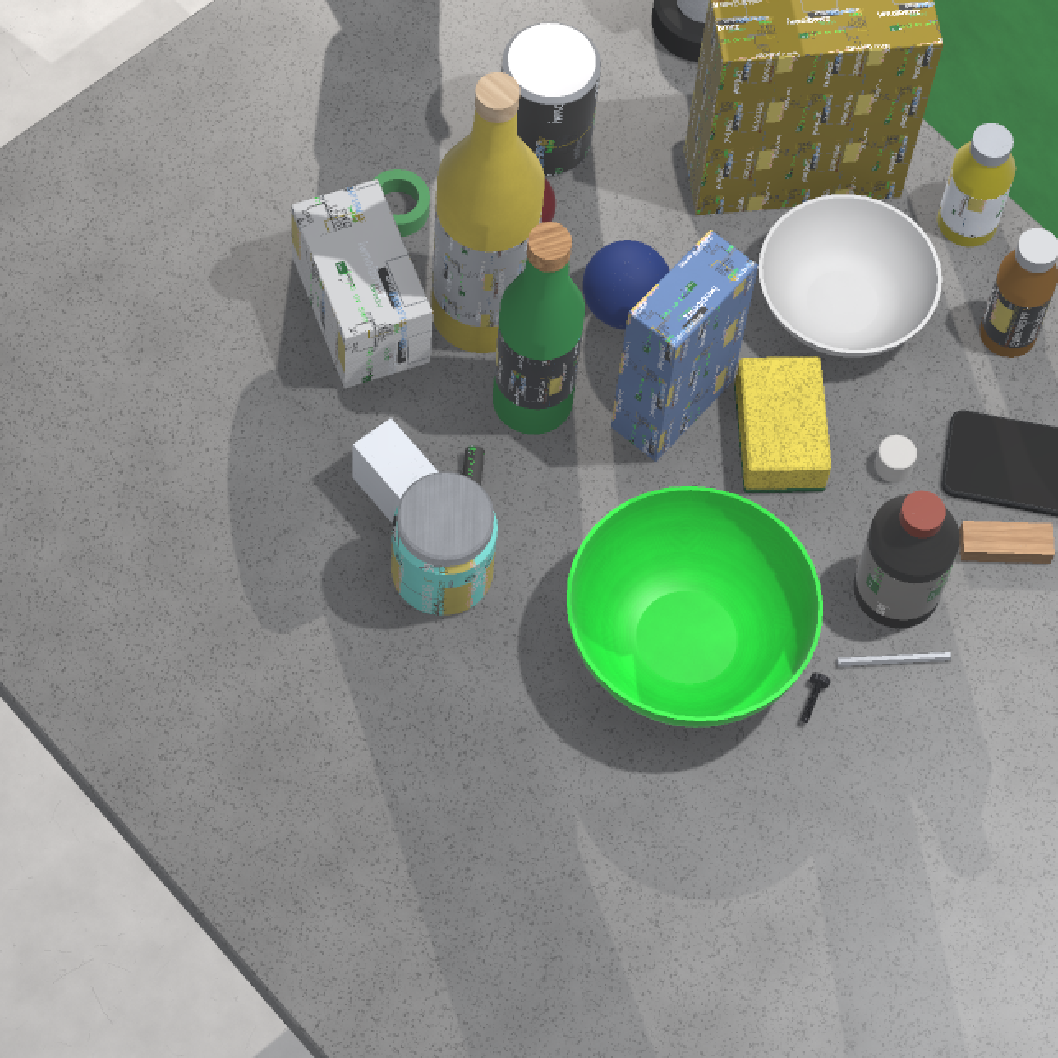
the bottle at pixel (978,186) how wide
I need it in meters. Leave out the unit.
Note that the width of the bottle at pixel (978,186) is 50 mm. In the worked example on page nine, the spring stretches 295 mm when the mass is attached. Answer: 0.05
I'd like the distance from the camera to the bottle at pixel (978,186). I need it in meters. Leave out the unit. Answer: 2.77
